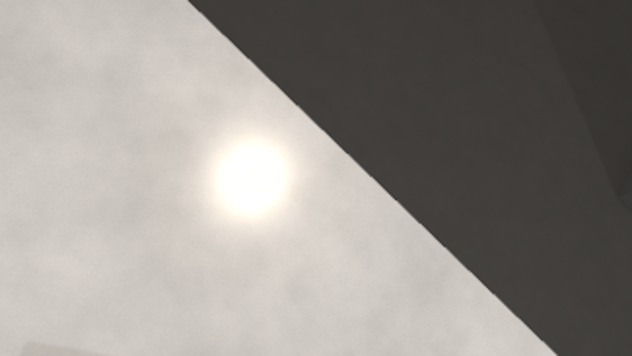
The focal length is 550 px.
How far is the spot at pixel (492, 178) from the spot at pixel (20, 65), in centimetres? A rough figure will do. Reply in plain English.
Close to 116 centimetres.

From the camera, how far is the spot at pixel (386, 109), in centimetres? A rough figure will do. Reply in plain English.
I'd estimate 124 centimetres.

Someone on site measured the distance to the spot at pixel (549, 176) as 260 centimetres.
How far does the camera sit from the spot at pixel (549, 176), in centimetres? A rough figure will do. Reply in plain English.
From what you told me, 260 centimetres.

